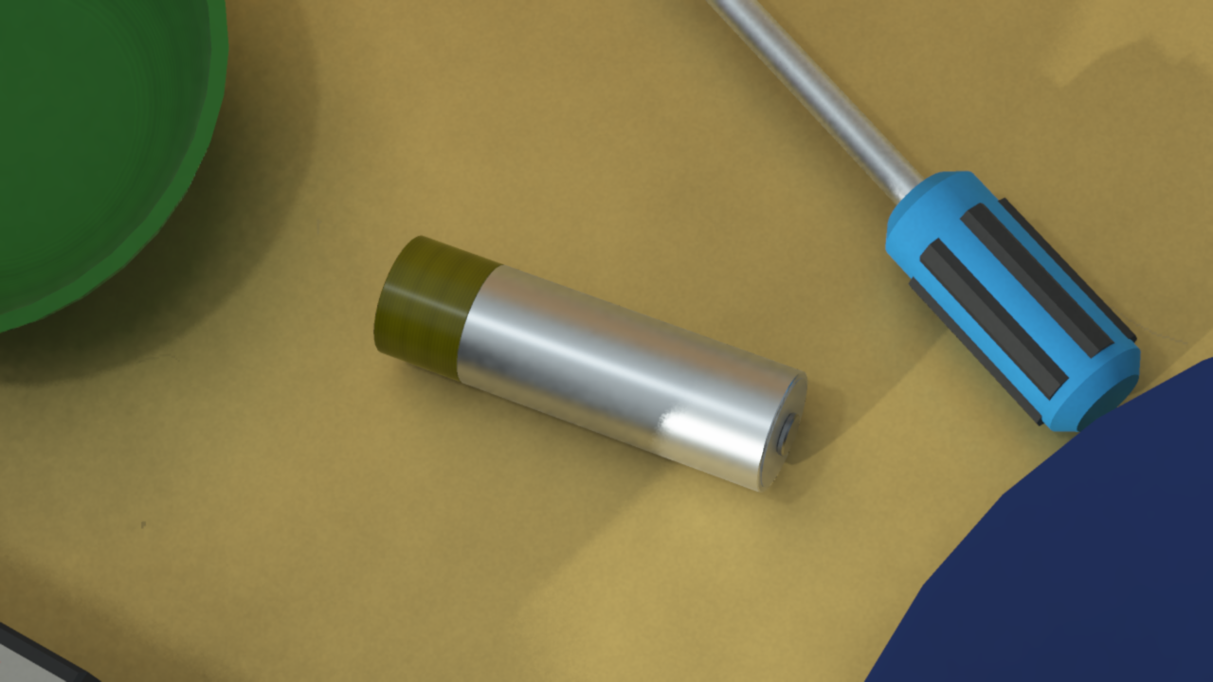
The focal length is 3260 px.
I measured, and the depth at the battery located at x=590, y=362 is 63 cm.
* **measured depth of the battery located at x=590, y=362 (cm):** 63
